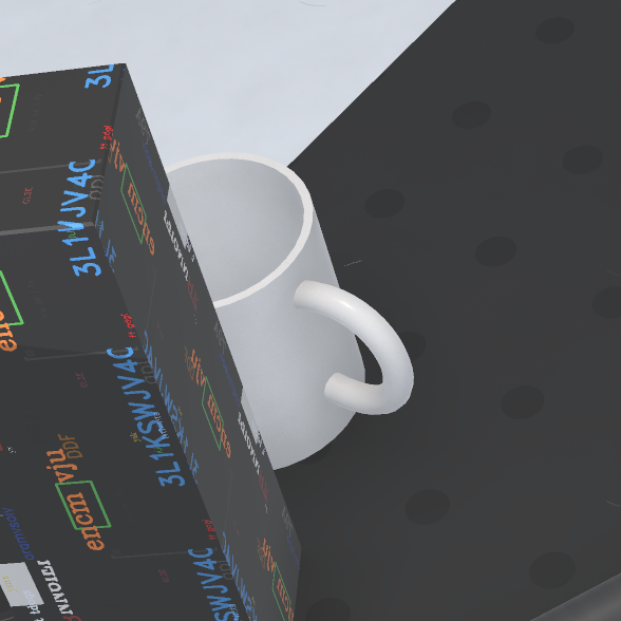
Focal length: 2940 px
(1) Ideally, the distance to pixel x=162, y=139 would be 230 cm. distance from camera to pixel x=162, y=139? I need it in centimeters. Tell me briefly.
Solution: Roughly 239.9 cm.
